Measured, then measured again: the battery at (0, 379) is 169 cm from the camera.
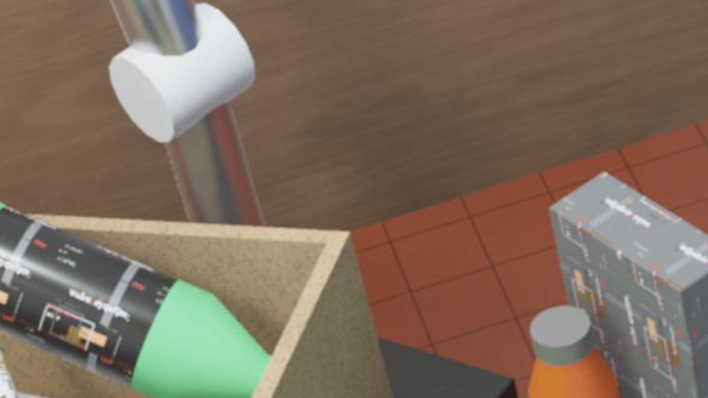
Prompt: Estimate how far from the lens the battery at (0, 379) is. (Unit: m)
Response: 1.69

